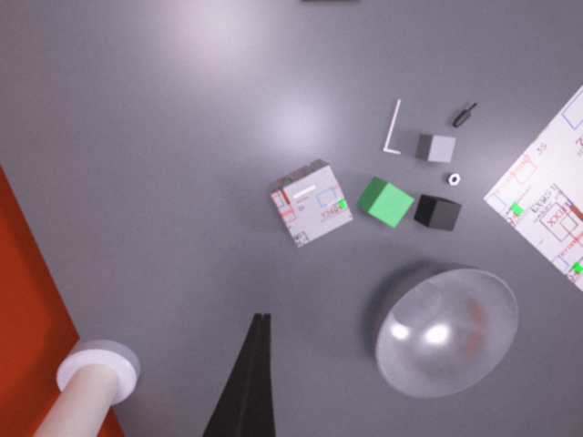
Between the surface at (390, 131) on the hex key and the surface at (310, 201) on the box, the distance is 5.2 in.
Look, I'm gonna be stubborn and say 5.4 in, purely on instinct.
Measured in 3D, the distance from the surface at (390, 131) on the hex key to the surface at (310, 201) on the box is 5.2 in.
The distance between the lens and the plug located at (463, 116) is 14.2 in.
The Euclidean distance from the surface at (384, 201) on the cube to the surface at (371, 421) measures 15.3 in.
